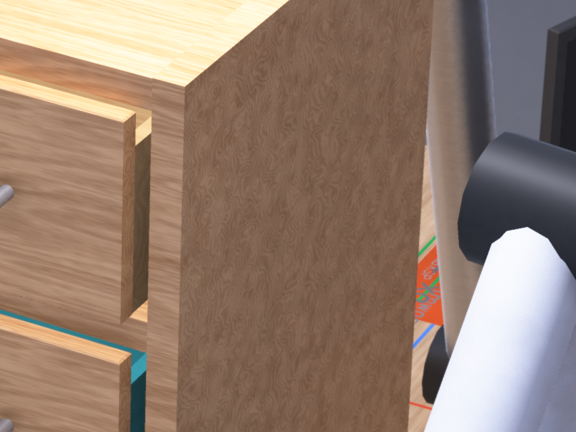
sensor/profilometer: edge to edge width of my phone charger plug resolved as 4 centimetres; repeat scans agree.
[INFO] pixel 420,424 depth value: 259 centimetres
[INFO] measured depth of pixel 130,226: 185 centimetres
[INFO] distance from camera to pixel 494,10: 484 centimetres
